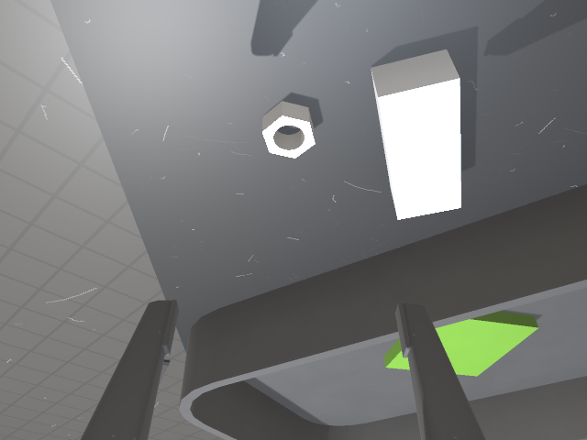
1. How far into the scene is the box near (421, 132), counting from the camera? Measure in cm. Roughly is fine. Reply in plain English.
Close to 18 centimetres.
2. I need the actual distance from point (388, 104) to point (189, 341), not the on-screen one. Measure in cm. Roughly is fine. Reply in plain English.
It's about 22 centimetres.
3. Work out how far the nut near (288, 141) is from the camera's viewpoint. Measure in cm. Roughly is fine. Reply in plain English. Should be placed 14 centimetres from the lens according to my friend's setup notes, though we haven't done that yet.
Roughly 20 centimetres from the viewpoint.
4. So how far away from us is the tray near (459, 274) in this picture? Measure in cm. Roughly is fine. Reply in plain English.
About 24 centimetres from the camera.
